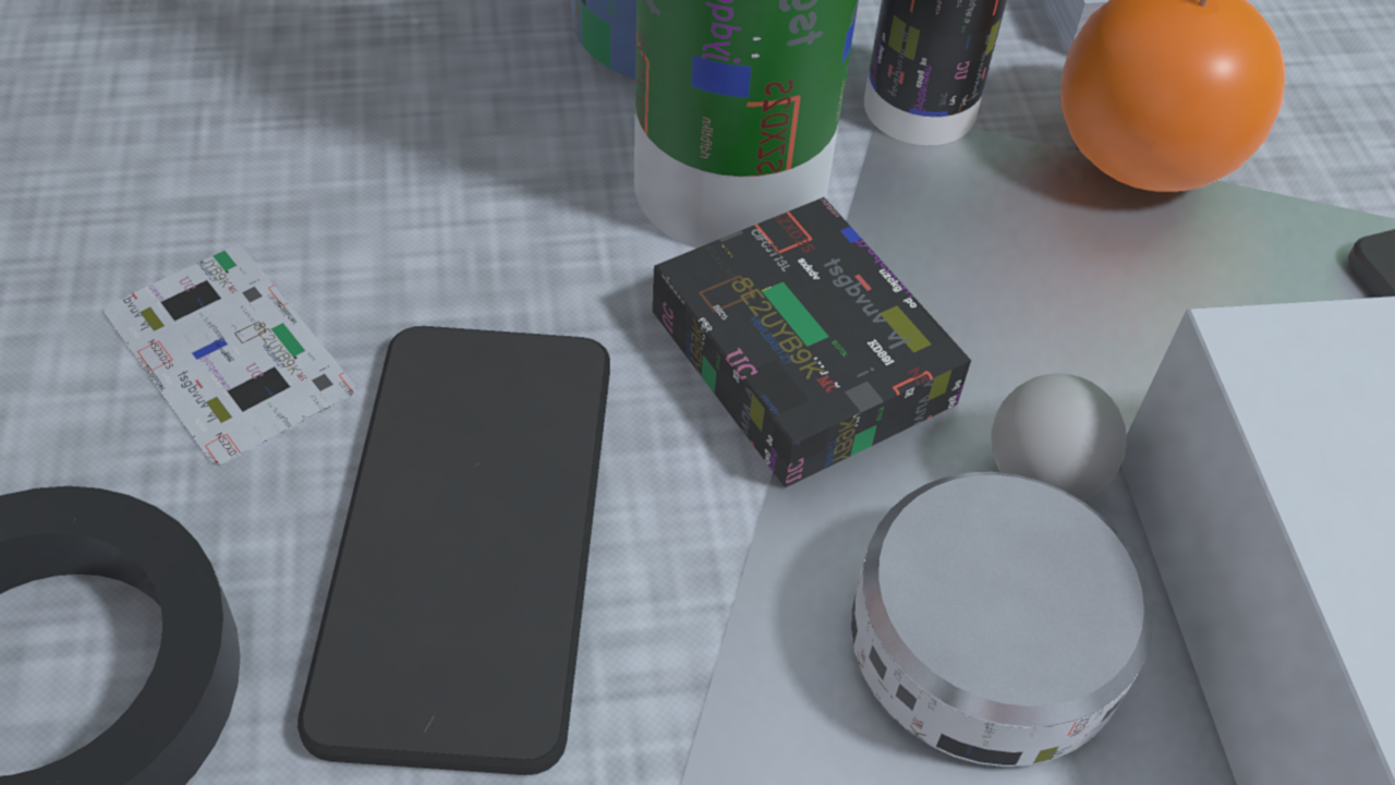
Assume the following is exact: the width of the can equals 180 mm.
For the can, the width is 180 mm.
